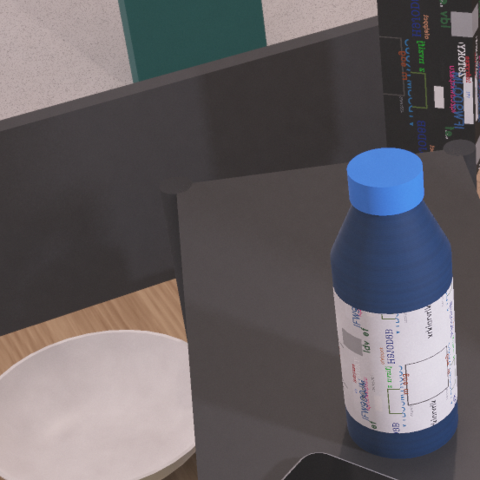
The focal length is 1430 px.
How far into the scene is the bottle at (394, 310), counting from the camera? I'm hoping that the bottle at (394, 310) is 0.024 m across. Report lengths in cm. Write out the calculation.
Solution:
Physical size ~ 4.9 cm
Edge pixels: (335, 308), (453, 298)
Size in pixels = sqrt((453 - 335)**2 + (308 - 298)**2) = 118 px
Distance from the camera = focal length * physical size / size in pixels = 1430 * 4.9 / 118 = 59.4 cm
